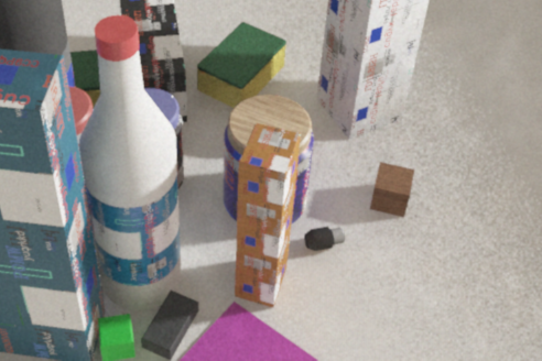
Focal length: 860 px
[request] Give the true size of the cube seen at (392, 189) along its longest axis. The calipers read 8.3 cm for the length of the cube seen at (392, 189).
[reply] 8.3 cm
